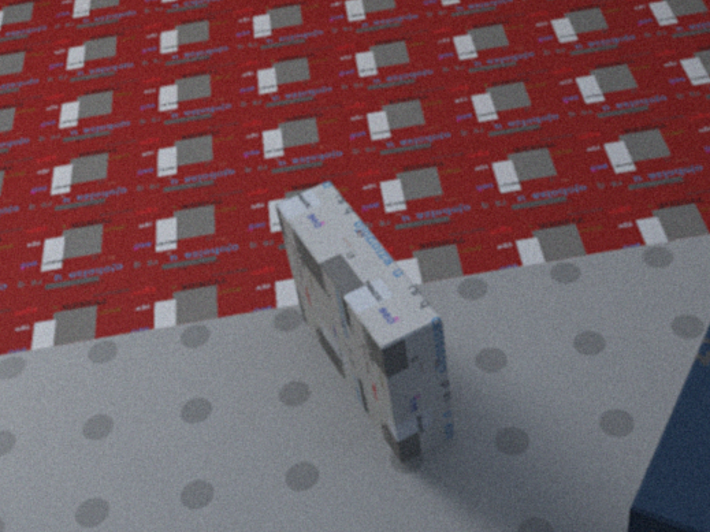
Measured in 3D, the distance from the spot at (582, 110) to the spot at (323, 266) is 65 inches.
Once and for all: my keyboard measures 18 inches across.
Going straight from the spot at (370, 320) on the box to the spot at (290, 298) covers 54 inches.
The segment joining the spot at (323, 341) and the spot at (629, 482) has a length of 6 inches.
